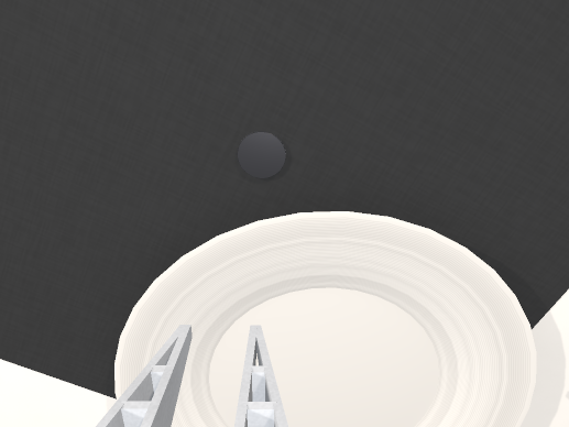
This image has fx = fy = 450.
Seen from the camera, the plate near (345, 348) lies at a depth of 263 millimeters.
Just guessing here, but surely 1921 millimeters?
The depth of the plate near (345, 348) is 263 millimeters.
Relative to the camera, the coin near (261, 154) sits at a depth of 218 millimeters.
